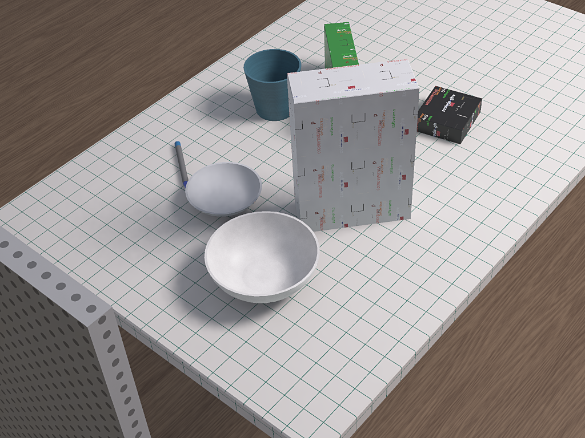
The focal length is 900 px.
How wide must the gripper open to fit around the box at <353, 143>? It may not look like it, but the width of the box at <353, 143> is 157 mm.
Width-wise, the box at <353, 143> comes in at 157 mm.
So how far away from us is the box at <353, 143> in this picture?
The z-distance from the camera to the box at <353, 143> is 1120 mm.
